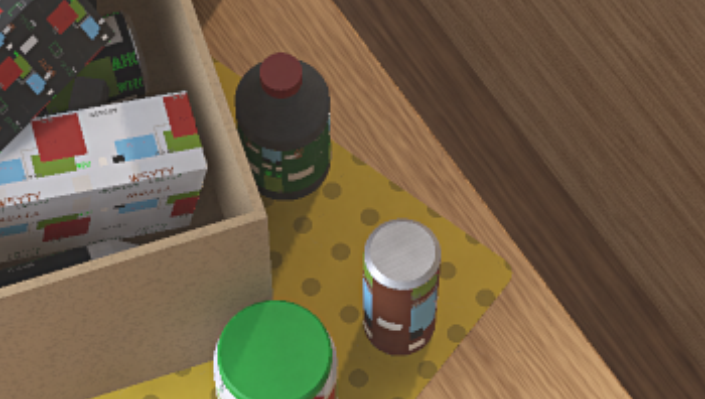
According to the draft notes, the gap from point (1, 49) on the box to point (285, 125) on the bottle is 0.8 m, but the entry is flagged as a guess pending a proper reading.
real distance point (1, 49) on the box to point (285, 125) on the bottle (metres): 0.2
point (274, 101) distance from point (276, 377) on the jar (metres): 0.2
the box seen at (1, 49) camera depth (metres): 1.7
